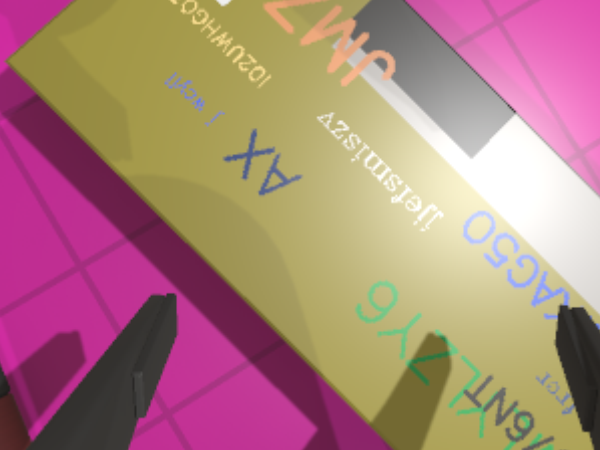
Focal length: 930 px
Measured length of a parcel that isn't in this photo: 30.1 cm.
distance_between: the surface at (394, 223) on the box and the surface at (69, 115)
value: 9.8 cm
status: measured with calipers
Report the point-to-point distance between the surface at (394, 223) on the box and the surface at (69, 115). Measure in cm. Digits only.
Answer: 9.8
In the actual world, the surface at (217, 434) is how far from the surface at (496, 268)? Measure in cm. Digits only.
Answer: 10.4
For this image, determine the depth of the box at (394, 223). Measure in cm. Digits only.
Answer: 27.3
